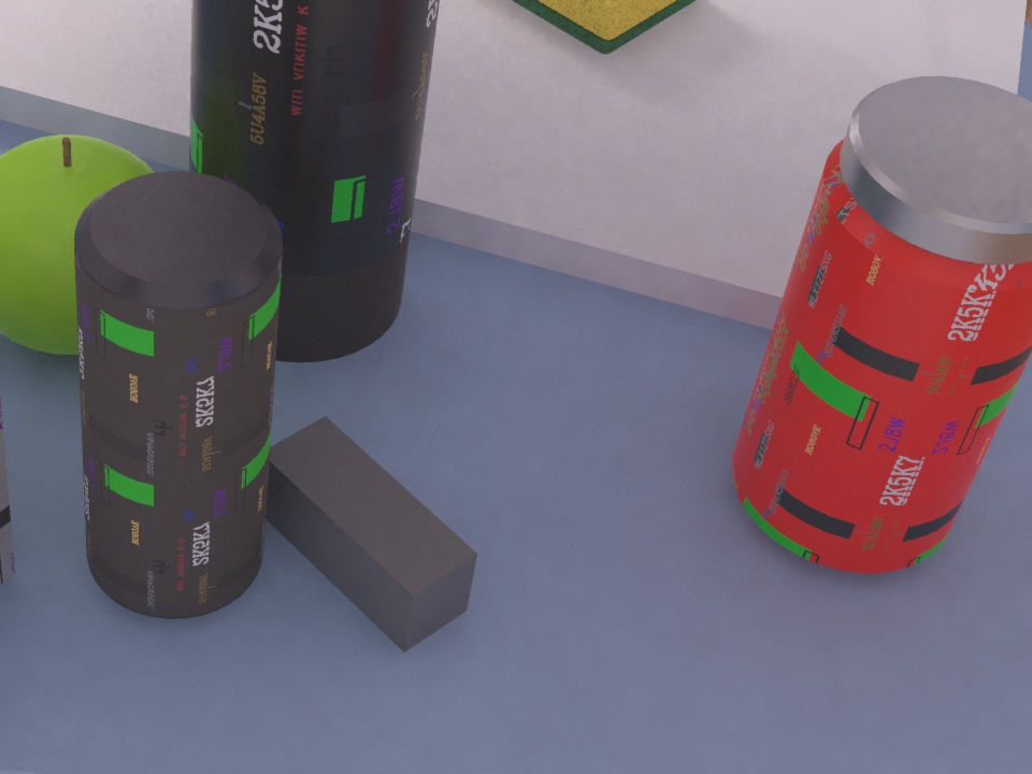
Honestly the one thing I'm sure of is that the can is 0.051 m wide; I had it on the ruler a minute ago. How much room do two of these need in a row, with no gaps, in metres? That comes to 0.102 m.
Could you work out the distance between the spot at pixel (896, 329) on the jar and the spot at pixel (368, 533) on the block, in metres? The 3D distance between the spot at pixel (896, 329) on the jar and the spot at pixel (368, 533) on the block comes to 0.165 m.
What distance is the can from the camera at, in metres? Seen from the camera, the can lies at a depth of 0.486 m.
